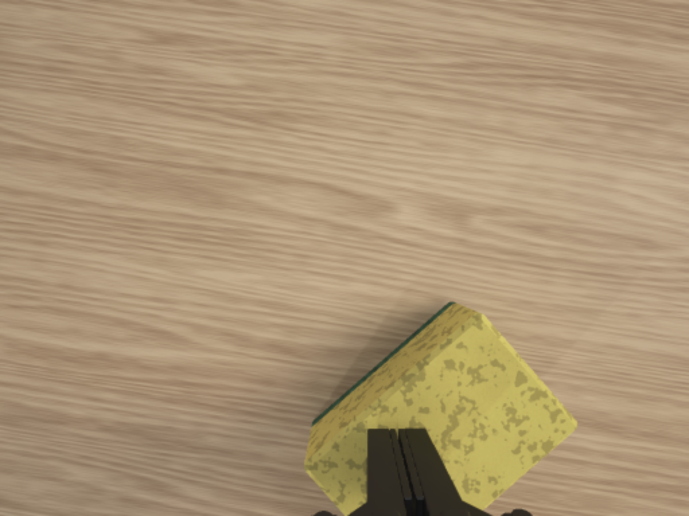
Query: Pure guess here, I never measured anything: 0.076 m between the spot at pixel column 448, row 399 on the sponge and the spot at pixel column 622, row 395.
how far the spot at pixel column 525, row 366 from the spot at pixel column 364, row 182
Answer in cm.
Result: 10 cm
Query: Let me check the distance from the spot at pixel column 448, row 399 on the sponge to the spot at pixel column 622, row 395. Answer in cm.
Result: 9.9 cm
